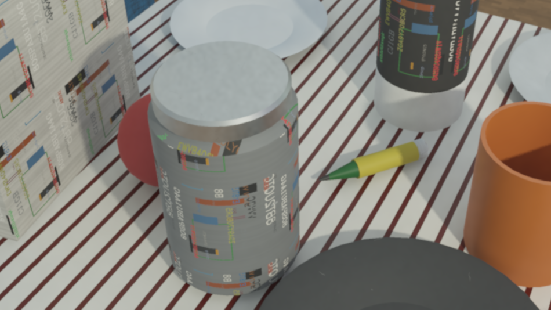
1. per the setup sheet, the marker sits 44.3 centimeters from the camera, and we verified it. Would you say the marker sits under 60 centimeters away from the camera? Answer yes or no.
yes
